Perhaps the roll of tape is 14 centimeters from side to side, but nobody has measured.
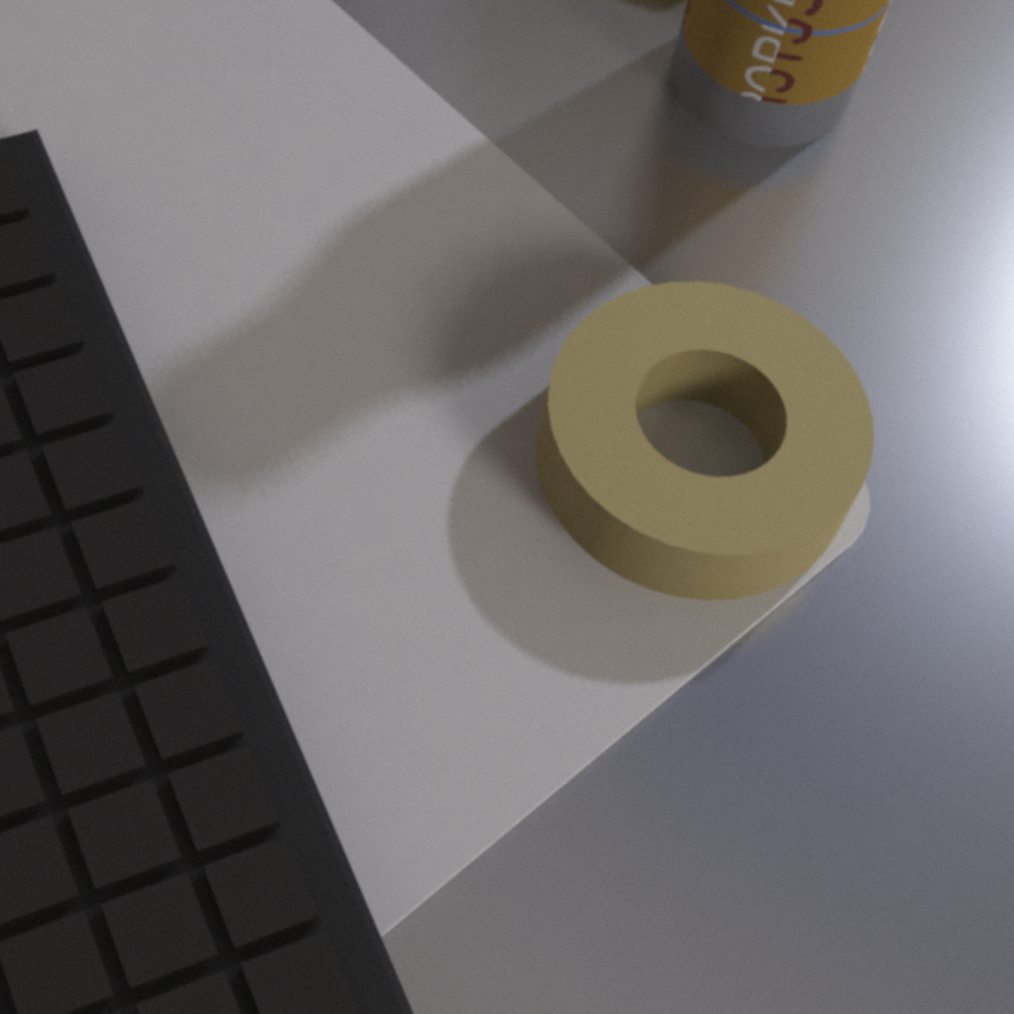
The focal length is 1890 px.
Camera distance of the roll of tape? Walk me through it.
Real size ≈ 6.7 cm
Edge pixels: (544, 401), (863, 481)
Apparent size = √((863 − 544)² + (481 − 401)²) = 329 px
Distance = focal length × real size ÷ apparent size = 1890 × 6.7 ÷ 329 = 38.5 cm
